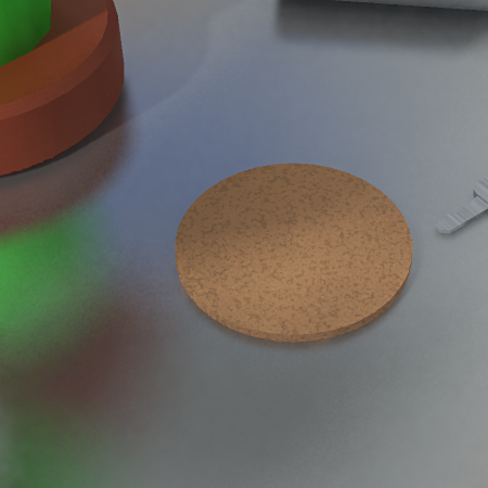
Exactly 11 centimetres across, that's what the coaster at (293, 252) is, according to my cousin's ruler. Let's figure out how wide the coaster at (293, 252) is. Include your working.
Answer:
Physical size = 11.0 cm (your figure)
Answer: 11.0 cm
